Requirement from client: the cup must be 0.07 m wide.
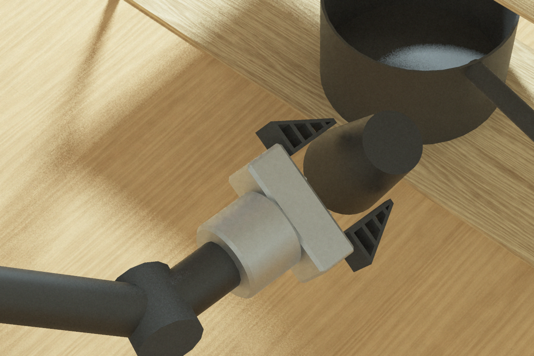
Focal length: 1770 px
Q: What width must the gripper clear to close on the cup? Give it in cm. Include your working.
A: Depth ≈ 144.6 cm
Endpoints: (342, 125), (388, 190)
Apparent span = sqrt((388 - 342)^2 + (190 - 125)^2) = 80 px
Physical span = depth * apparent span / focal length = 144.6 * 80 / 1770 = 6.5 cm
